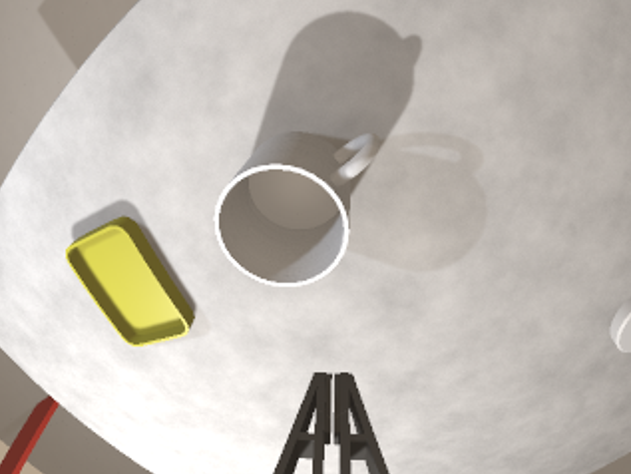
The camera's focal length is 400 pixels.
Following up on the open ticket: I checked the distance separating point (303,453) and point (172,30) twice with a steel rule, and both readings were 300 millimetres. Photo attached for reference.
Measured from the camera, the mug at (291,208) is 332 millimetres away.
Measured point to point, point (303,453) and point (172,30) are 300 millimetres apart.
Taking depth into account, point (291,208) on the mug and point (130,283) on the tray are 202 millimetres apart.
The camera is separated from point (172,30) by 272 millimetres.
